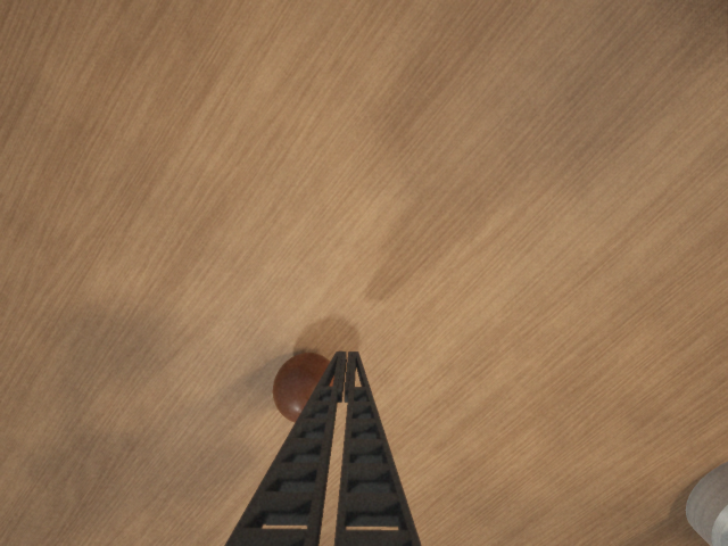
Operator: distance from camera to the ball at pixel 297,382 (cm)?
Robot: 15 centimetres
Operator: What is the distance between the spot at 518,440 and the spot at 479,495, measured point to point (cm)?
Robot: 6 centimetres
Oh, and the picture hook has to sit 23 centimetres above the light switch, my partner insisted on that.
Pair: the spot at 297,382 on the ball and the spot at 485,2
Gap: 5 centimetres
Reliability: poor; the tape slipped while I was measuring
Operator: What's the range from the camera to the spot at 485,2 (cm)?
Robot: 14 centimetres
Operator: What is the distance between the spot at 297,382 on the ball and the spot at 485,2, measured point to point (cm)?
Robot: 21 centimetres
